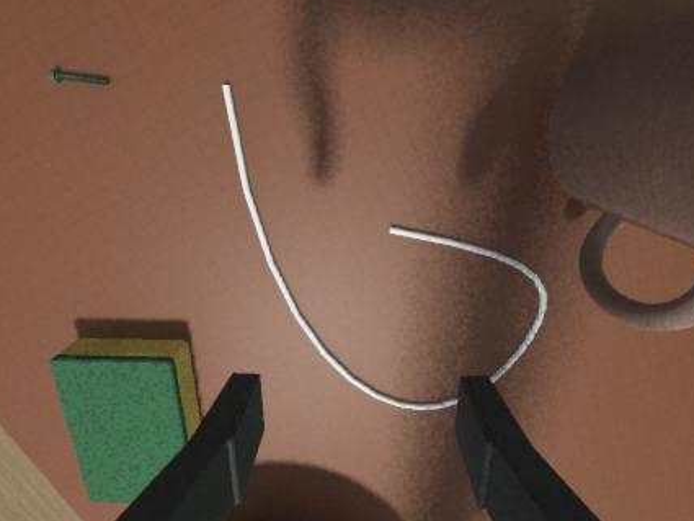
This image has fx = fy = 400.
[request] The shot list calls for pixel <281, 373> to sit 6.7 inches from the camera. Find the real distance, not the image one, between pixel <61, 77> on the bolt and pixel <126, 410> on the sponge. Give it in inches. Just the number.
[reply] 7.3
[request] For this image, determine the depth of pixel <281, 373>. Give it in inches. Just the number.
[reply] 10.1
